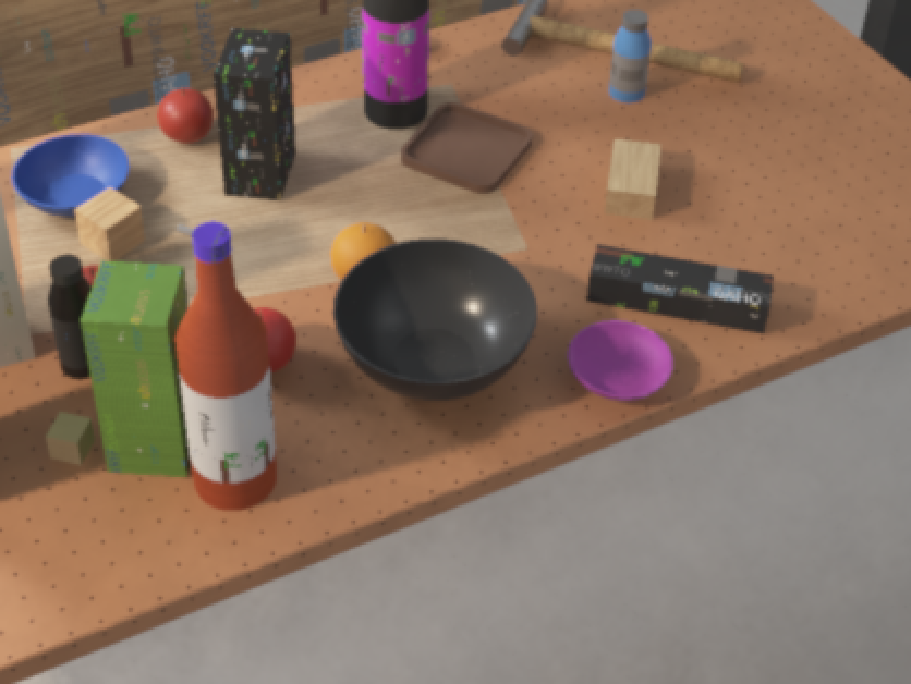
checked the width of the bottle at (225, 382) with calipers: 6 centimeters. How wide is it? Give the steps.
Physical size = 6.0 cm (given)
Answer: 6.0 cm
